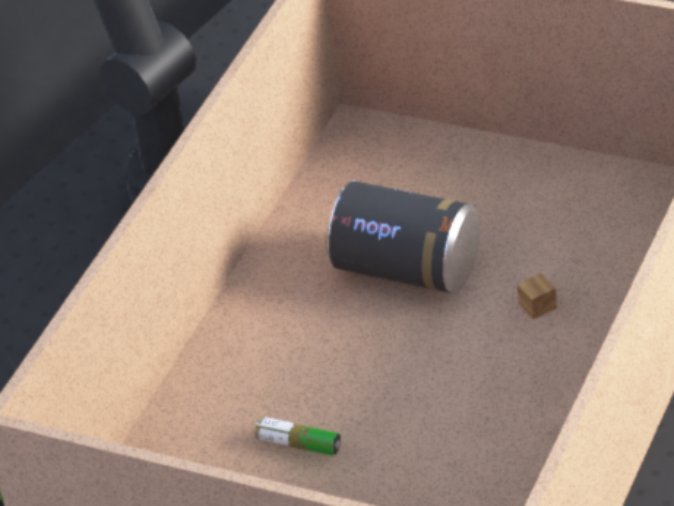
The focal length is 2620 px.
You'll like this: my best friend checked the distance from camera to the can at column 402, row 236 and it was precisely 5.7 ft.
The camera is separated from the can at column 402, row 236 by 5.7 ft.
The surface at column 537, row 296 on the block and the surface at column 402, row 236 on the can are 0.3 ft apart.
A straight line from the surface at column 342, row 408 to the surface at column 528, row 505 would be 0.9 ft long.
